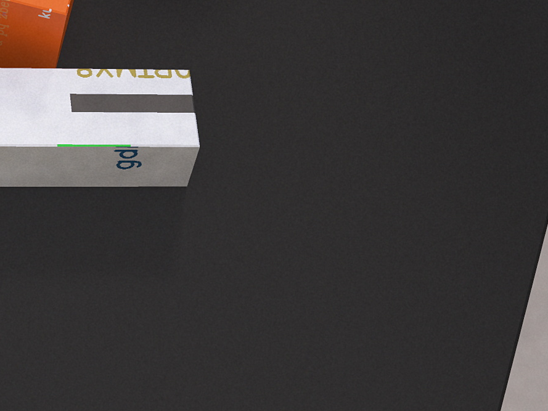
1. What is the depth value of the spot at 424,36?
about 1278 mm
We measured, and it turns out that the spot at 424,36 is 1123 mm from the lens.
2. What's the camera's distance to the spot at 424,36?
1123 mm
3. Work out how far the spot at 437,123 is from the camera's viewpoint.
about 1097 mm
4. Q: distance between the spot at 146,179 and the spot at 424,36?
about 169 mm
